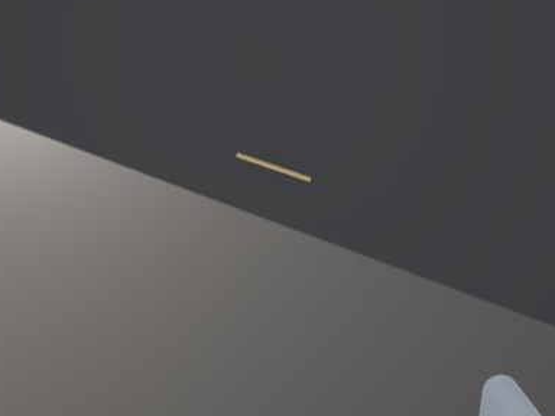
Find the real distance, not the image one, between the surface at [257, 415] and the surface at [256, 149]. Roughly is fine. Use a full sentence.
The 3D distance between the surface at [257, 415] and the surface at [256, 149] comes to 20cm.
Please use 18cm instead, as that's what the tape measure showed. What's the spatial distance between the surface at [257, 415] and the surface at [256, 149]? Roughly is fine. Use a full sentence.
A string stretched from the surface at [257, 415] to the surface at [256, 149] would measure 18cm.
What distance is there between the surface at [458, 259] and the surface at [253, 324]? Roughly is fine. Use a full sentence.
Between the surface at [458, 259] and the surface at [253, 324], the distance is 13cm.
